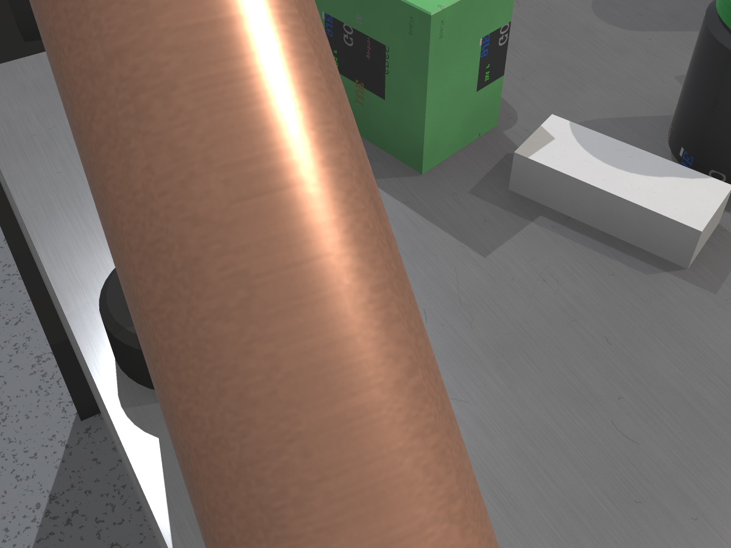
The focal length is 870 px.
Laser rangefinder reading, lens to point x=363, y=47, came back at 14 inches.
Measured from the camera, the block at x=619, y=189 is 13.2 inches away.
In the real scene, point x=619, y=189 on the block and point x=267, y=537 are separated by 11 inches, point to point.
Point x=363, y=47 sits 14 inches from the camera.
